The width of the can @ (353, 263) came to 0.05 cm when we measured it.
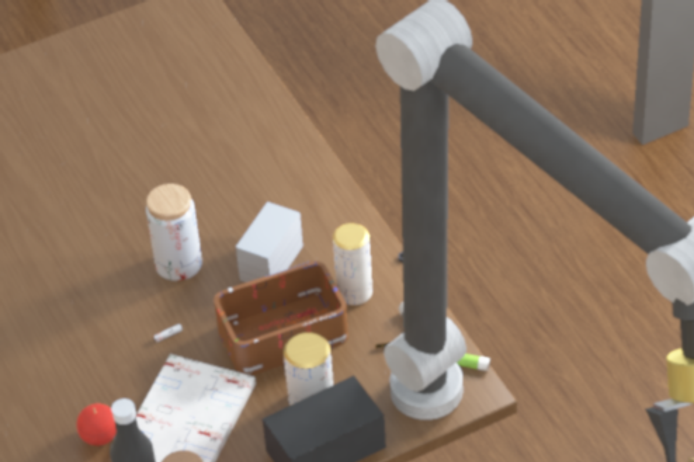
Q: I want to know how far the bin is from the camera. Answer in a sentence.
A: It's roughly 3.46 m from the lens.
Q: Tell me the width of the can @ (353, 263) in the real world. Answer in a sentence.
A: About 0.05 m, going by the photo. Is 0.05 cm a typo?
